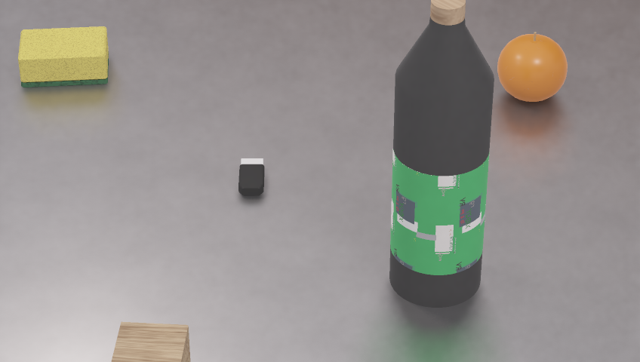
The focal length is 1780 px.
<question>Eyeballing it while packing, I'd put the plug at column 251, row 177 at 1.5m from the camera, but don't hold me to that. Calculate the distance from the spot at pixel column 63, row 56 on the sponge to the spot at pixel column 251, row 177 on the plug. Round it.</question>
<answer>~0.3m</answer>
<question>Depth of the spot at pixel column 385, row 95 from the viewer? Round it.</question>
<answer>~2m</answer>
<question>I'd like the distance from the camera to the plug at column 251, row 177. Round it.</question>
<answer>~1.8m</answer>
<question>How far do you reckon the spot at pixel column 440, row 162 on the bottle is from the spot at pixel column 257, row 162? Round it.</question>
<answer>~0.3m</answer>
